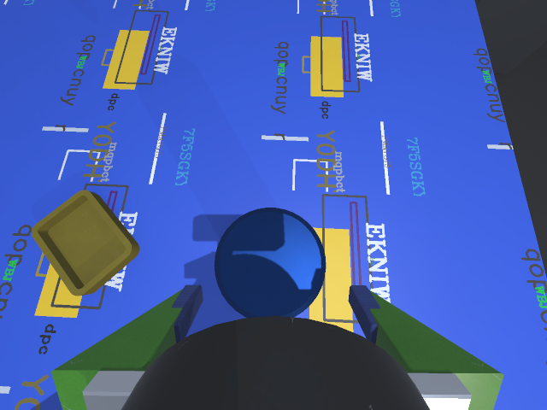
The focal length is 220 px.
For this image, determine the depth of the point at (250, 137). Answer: Somewhere near 291 millimeters.
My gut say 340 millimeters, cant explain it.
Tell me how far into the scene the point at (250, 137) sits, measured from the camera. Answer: Maybe 291 millimeters.
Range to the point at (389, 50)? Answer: 328 millimeters or so.
